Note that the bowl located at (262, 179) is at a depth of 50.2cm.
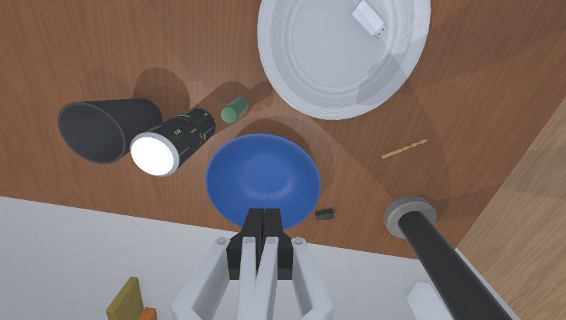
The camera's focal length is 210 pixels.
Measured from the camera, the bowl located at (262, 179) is 50.2cm away.
